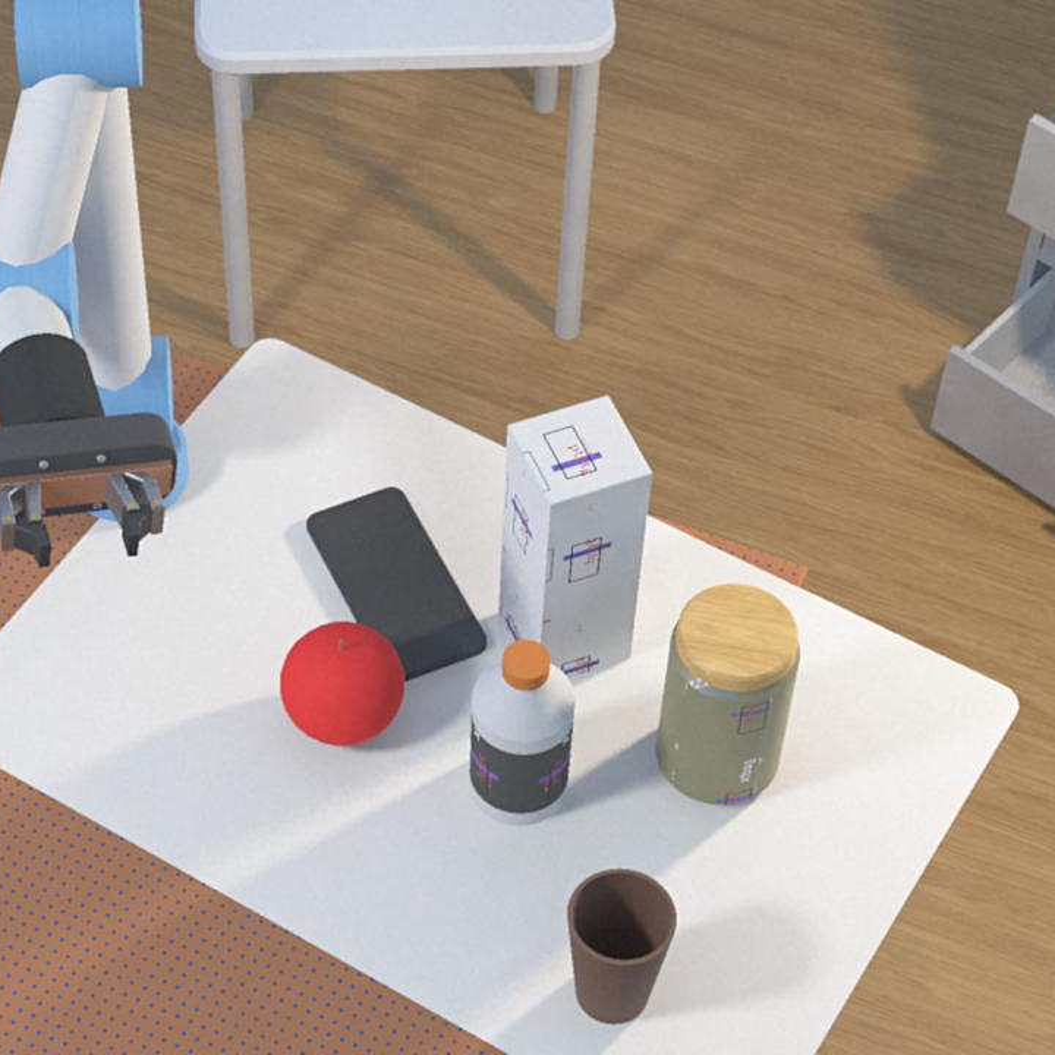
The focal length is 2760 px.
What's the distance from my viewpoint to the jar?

about 1.71 m

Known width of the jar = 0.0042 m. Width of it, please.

It looks closer to 0.08 m, so I'd double-check that 0.0042 m.

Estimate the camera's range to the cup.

about 1.71 m

